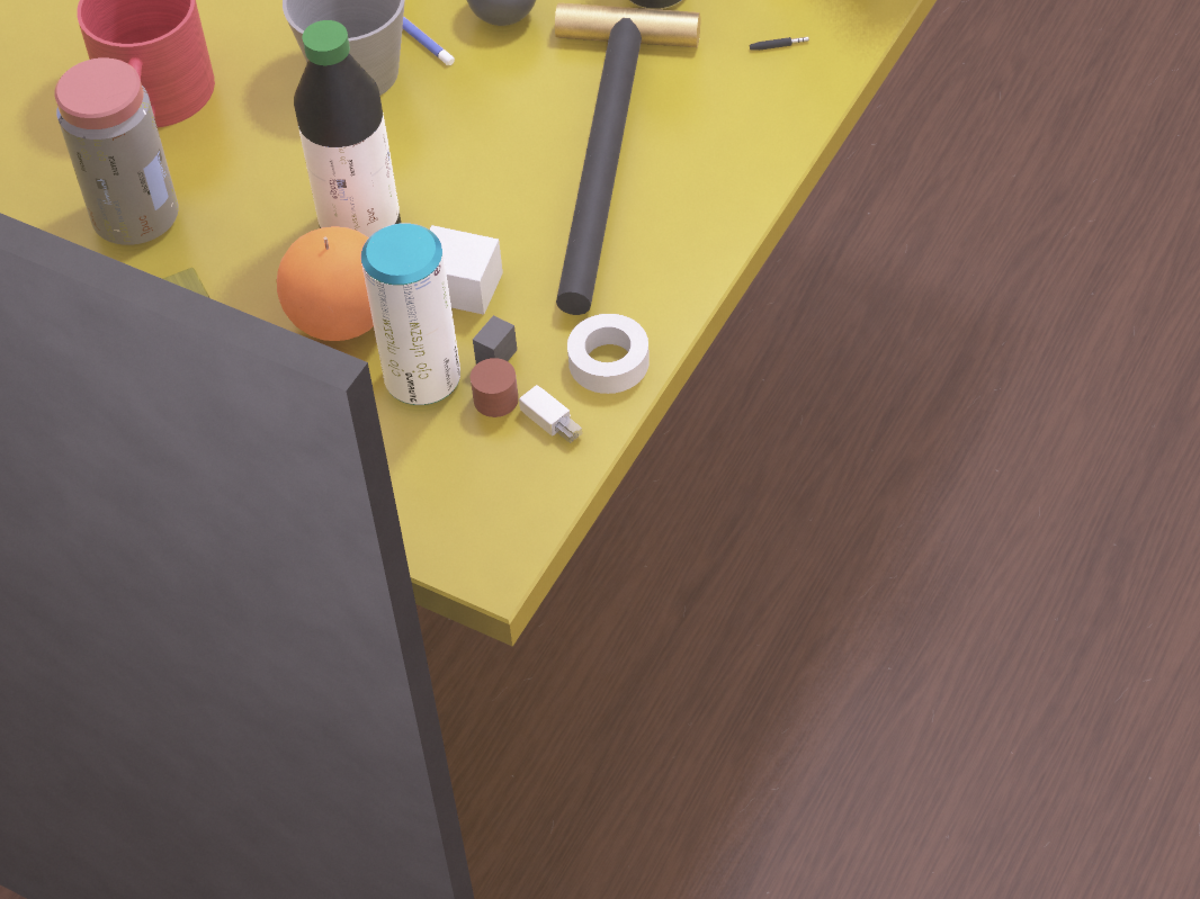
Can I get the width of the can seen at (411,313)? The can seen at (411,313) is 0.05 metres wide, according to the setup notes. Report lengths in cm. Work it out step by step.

True span ≈ 5.0 cm (your figure)
Answer: 5.0 cm
